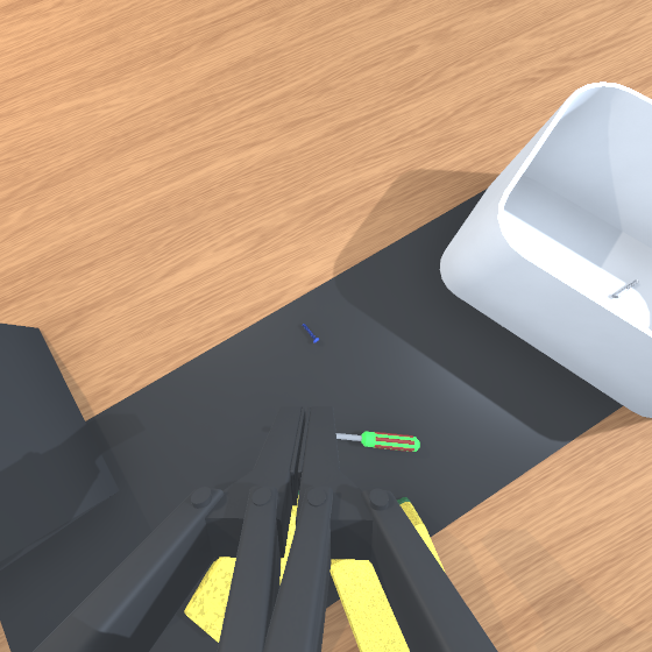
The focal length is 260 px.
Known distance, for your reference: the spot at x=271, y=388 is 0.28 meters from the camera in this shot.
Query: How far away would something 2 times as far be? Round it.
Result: That comes to 0.56 meters.
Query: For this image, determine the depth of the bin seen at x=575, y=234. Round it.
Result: It's 0.3 meters away.
